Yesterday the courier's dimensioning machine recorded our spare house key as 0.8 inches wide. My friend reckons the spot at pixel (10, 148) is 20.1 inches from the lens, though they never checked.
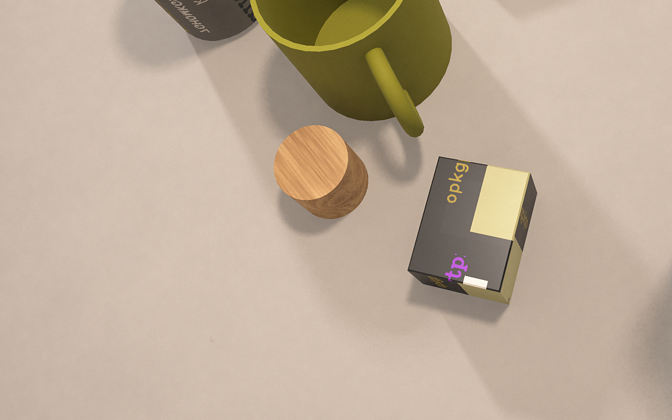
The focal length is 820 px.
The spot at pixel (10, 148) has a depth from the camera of 22.5 inches.
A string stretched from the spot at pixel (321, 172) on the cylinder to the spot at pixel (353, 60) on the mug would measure 2.6 inches.
